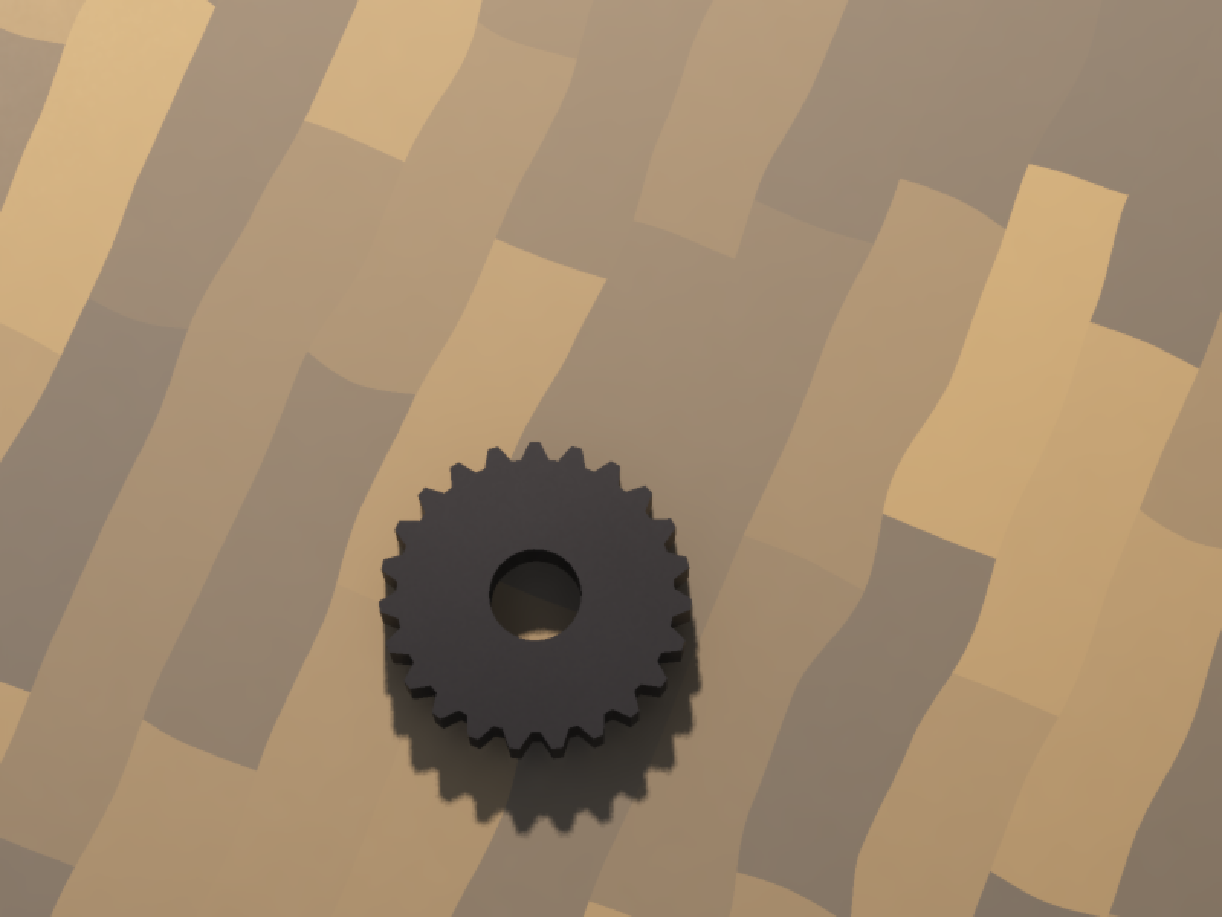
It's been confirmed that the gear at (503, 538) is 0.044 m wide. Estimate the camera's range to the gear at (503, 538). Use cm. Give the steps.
Physical size ≈ 4.4 cm, as given
Edge pixels: (381, 599), (691, 599)
Apparent size = 691 − 381 = 310 px
Focal length ≈ 3870 px
Distance = focal length × physical size ÷ apparent size = 3870 × 4.4 ÷ 310 = 54.9 cm
